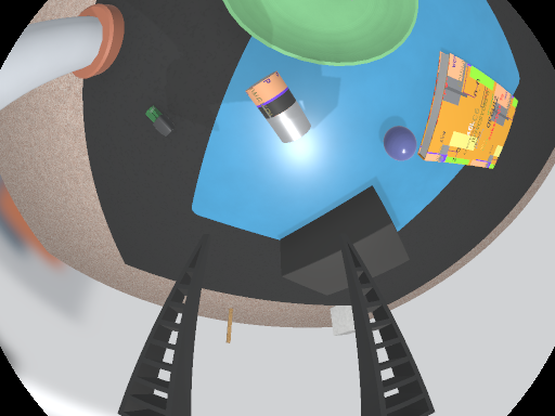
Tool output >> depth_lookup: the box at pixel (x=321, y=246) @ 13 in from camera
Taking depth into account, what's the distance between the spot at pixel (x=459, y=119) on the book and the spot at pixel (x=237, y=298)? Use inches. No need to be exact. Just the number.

149

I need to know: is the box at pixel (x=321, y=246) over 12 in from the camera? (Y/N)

Y

